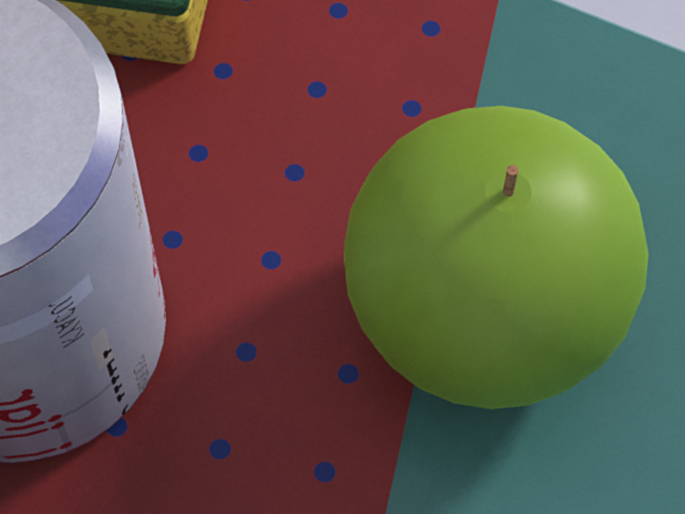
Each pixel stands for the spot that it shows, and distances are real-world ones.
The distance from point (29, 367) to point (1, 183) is 53 millimeters.
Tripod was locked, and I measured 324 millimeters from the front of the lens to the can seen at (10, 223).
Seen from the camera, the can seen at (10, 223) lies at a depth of 324 millimeters.
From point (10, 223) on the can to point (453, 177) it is 106 millimeters.
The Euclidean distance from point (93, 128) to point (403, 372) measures 105 millimeters.
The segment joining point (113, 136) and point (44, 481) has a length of 117 millimeters.
